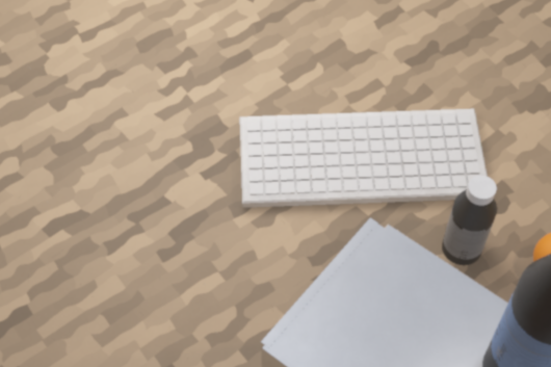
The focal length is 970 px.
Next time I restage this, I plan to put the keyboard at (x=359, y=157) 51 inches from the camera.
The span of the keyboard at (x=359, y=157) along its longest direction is 11.8 inches.
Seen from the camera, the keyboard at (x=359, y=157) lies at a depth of 47 inches.
